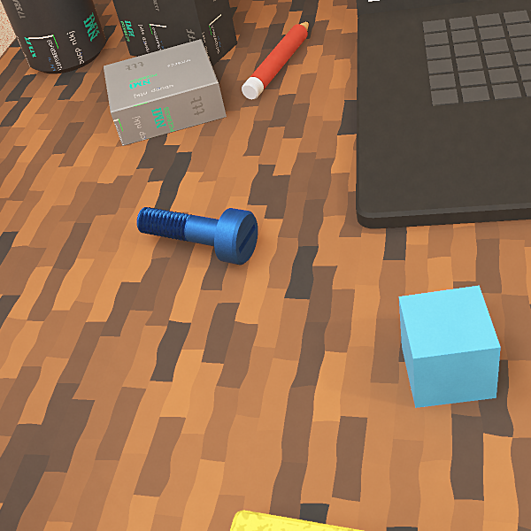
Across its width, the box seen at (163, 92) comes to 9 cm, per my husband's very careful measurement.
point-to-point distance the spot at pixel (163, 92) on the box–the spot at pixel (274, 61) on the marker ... 10.9 cm
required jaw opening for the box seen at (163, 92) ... 9 cm
